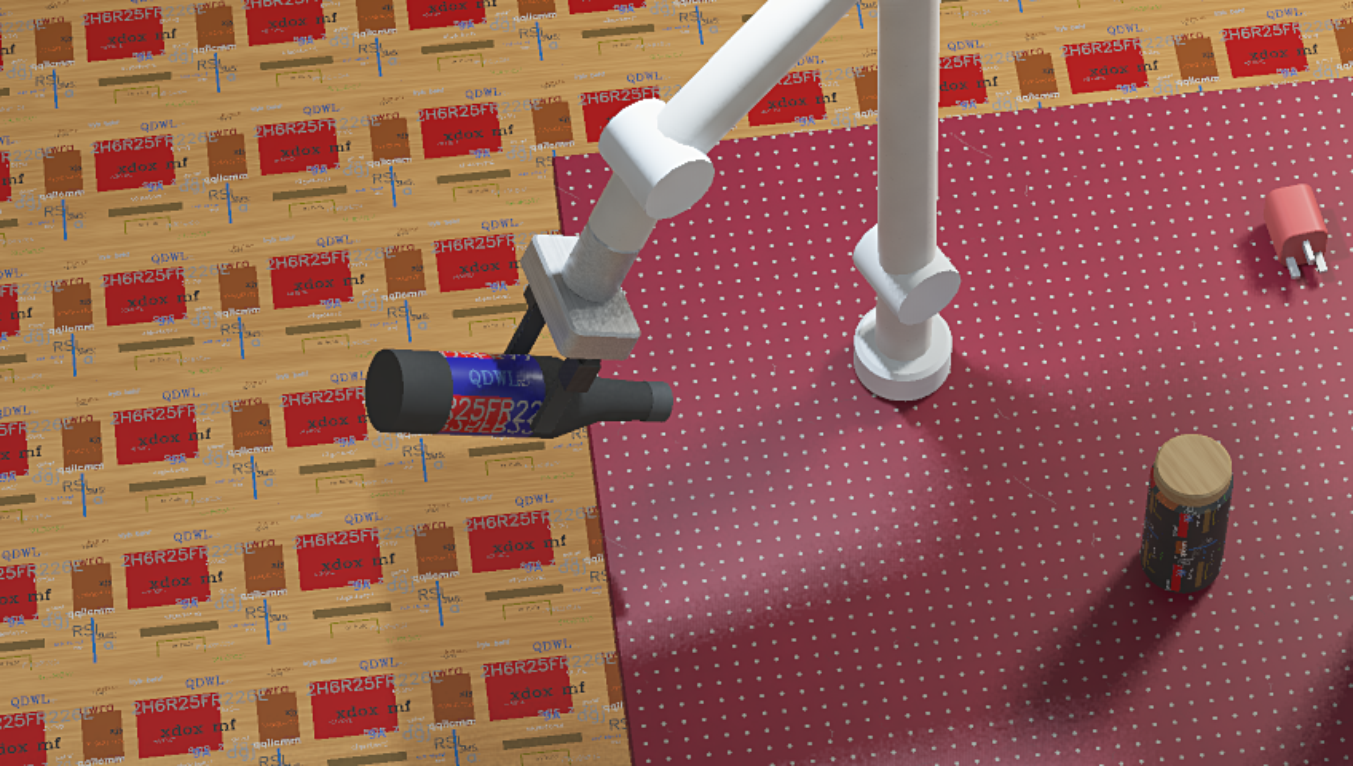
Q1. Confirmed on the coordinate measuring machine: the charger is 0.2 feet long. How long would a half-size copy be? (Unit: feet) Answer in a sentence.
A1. That comes to 0.1 feet.

